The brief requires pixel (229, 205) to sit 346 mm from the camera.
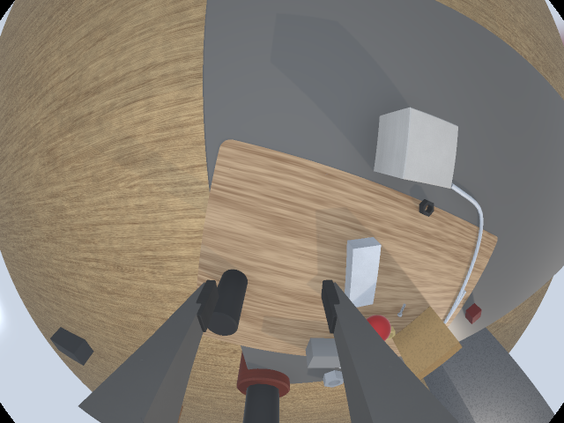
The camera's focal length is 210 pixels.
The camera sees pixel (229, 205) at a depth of 196 mm.
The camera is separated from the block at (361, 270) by 195 mm.
